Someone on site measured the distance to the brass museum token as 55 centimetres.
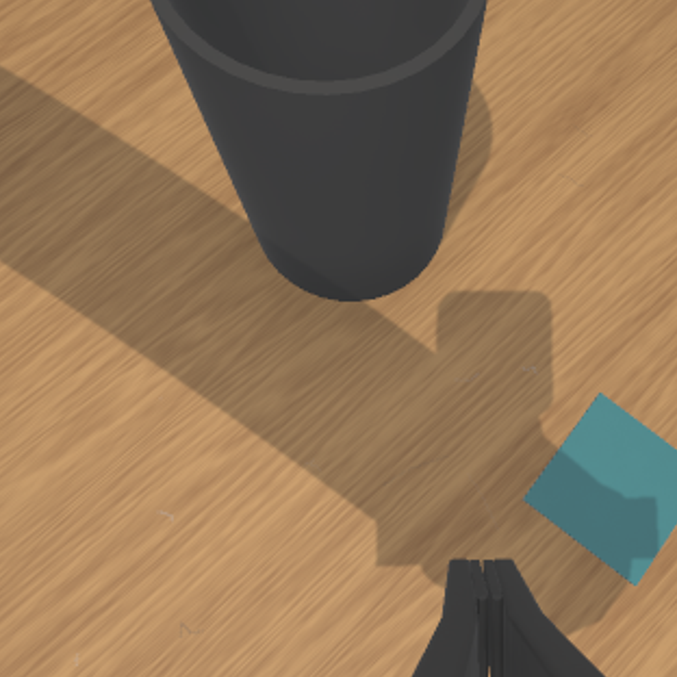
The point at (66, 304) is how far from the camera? Around 24 centimetres.
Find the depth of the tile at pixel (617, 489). Around 20 centimetres.
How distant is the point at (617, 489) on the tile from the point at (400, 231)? Around 12 centimetres.
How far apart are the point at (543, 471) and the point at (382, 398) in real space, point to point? Around 6 centimetres.
